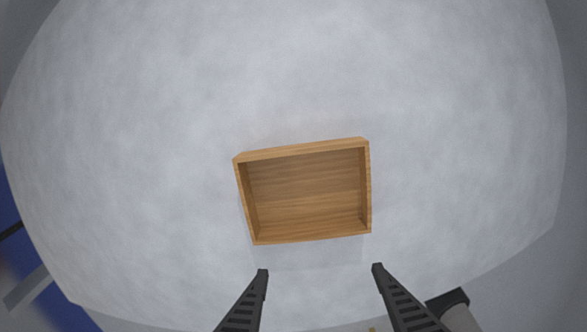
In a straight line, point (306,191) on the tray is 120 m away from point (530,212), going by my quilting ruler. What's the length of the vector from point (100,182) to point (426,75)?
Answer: about 0.512 m
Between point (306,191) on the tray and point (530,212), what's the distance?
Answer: About 0.467 m, going by the photo. Is 120 m a typo?
